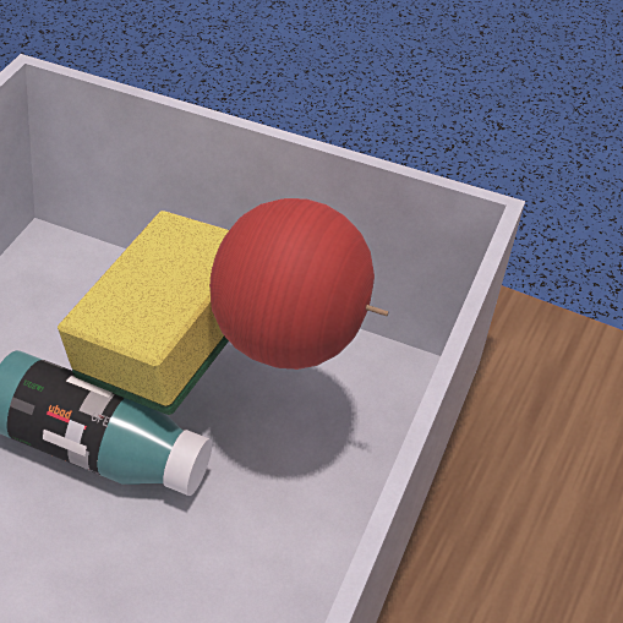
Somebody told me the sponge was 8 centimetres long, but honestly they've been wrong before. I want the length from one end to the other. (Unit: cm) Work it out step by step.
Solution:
Depth: about 60.8 cm
Edges: (101, 387), (223, 229)
Apparent size = sqrt((223 - 101)^2 + (387 - 229)^2) = 200 px
Focal length: about 1200 px
Real size = depth * apparent size / focal length = 60.8 * 200 / 1200 = 10.1 cm
